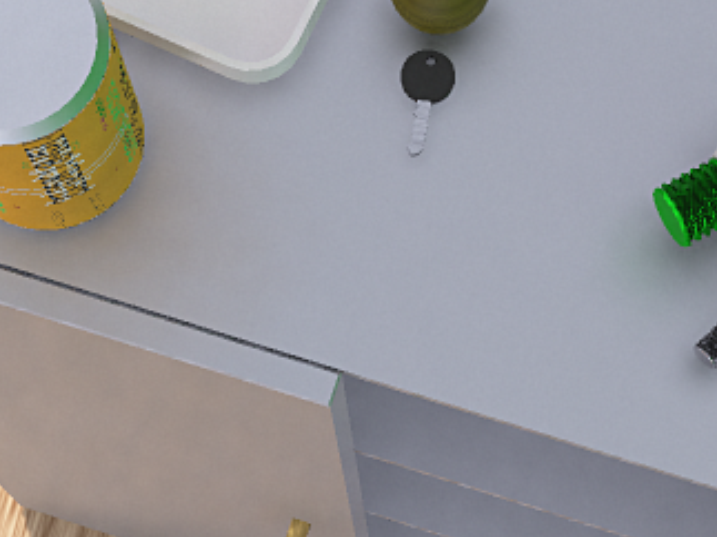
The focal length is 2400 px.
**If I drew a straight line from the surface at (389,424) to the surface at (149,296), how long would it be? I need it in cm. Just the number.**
17.8

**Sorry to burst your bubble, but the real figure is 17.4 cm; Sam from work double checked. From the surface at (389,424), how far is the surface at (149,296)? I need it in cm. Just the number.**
17.4

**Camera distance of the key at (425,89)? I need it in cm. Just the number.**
92

